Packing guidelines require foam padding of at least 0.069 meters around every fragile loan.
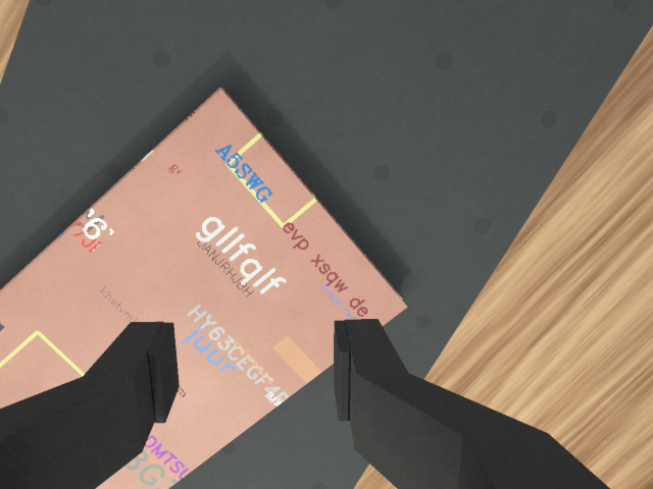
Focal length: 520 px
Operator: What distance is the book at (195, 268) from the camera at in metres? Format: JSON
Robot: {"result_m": 0.238}
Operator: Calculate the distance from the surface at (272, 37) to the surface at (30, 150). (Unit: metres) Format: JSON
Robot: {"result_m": 0.122}
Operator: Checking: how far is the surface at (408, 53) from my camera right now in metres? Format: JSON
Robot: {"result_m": 0.231}
